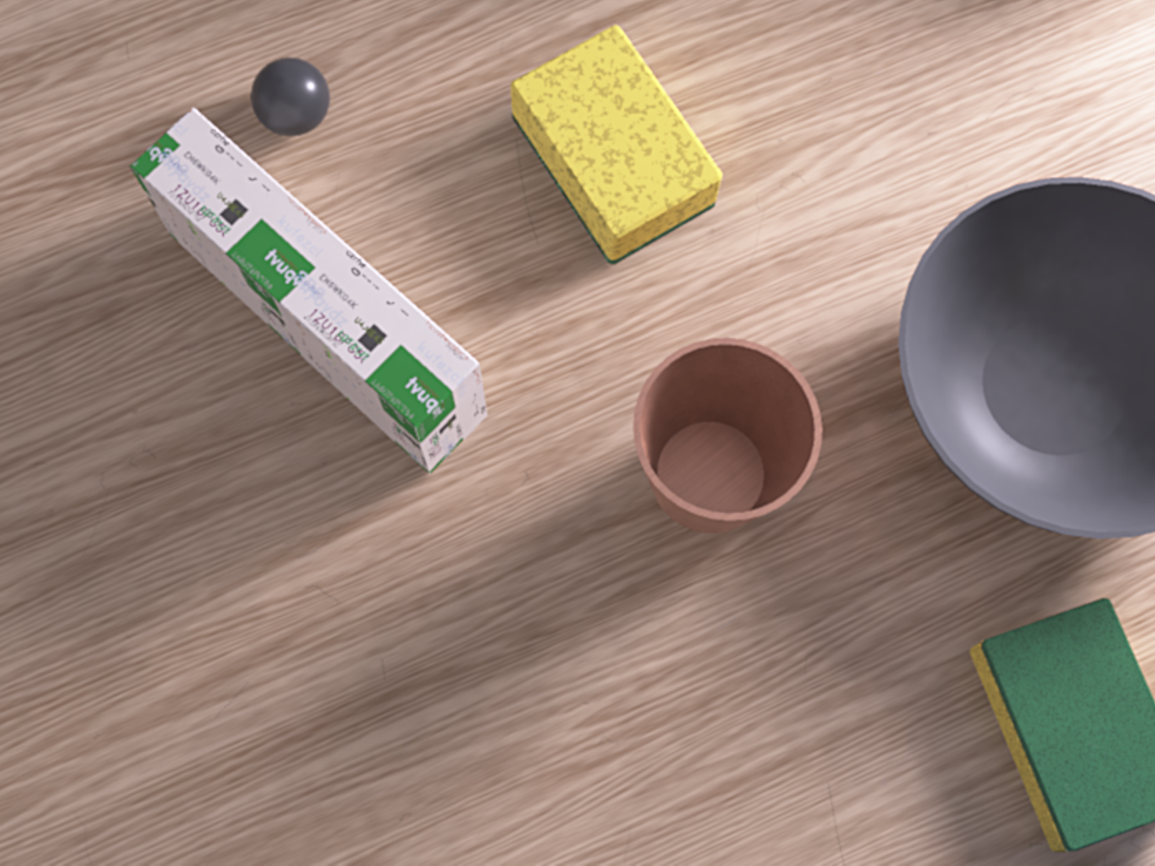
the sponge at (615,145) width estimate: 69 millimetres
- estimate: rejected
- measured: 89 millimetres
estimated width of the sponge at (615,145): 89 millimetres
